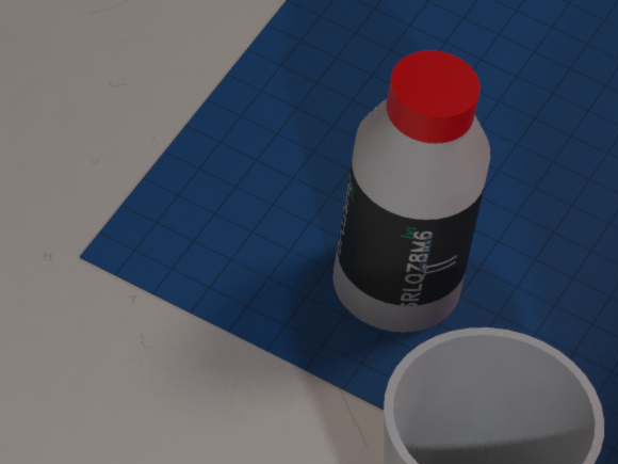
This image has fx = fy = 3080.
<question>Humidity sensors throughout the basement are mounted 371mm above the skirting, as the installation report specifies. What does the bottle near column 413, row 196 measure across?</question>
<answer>46mm</answer>
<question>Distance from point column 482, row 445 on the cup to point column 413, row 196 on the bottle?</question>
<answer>88mm</answer>
